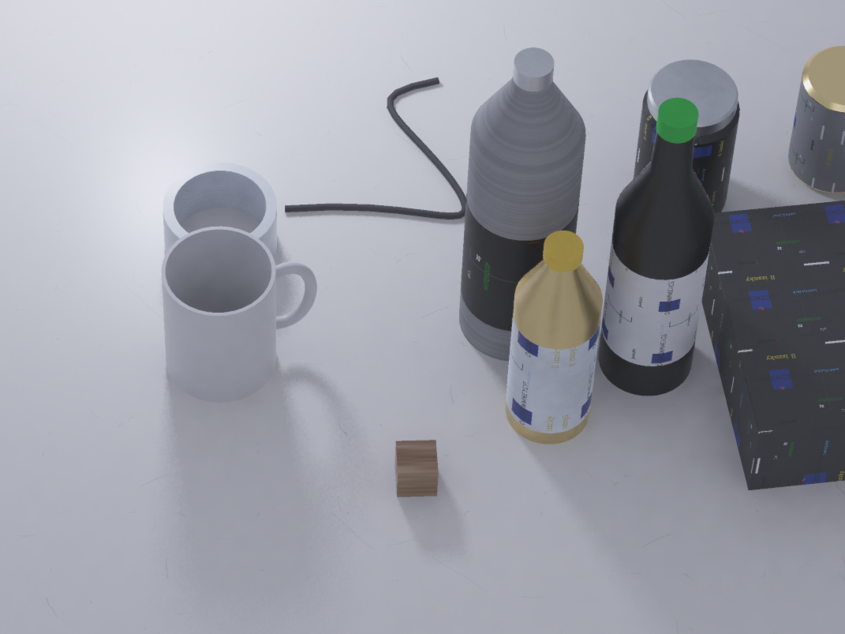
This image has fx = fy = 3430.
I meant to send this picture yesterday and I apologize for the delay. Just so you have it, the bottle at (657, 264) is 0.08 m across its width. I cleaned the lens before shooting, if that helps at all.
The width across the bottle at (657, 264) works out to 0.08 m.
